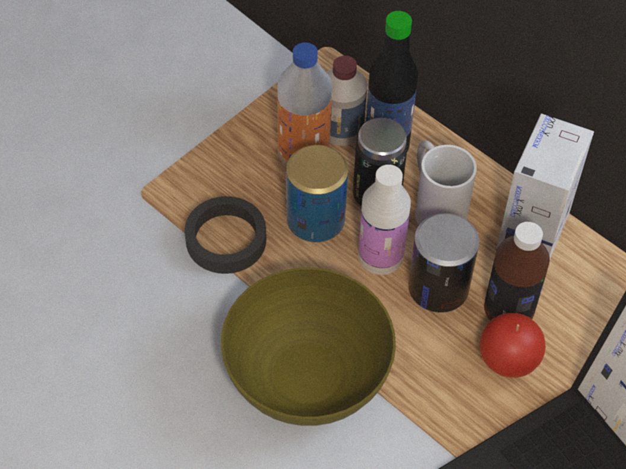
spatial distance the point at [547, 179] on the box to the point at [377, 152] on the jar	0.21 m.
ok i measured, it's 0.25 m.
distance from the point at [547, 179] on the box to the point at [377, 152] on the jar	0.25 m.
